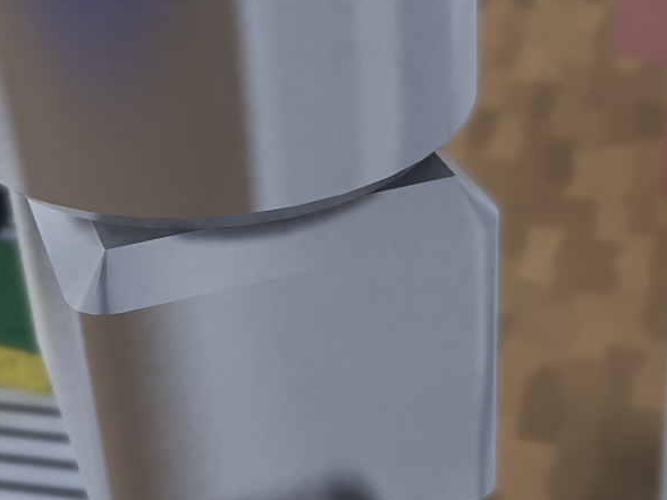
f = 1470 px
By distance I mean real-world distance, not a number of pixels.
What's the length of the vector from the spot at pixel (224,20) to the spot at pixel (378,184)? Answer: ~0.026 meters
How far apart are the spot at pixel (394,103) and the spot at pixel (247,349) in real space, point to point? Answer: ~0.029 meters
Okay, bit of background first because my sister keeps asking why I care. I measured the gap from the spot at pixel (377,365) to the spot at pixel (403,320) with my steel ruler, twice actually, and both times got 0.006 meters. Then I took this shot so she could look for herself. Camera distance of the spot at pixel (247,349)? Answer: ~0.153 meters
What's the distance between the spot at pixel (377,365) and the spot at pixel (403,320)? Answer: 0.006 meters
